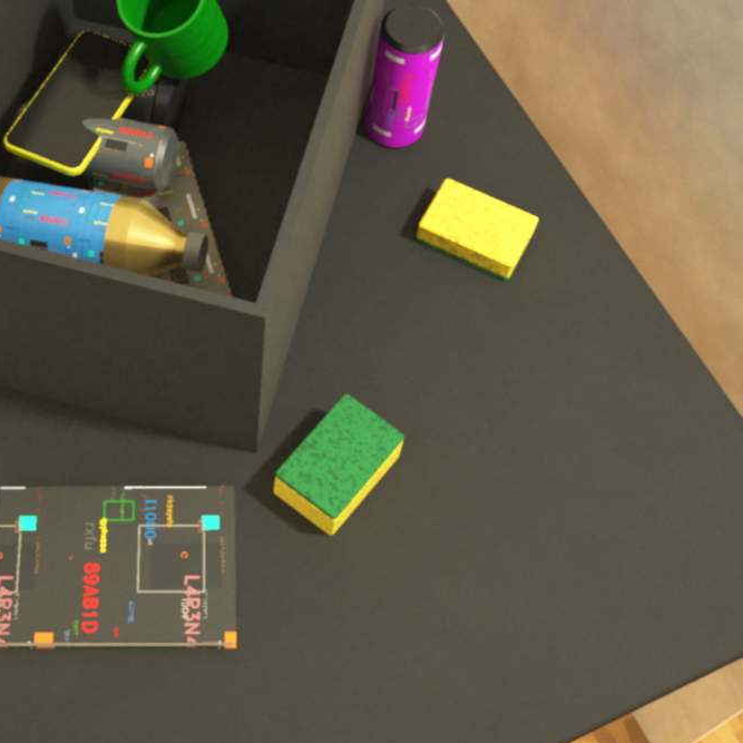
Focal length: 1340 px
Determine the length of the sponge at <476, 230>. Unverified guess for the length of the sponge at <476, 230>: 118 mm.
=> Roughly 88 mm.
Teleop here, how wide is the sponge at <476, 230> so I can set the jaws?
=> Roughly 62 mm.
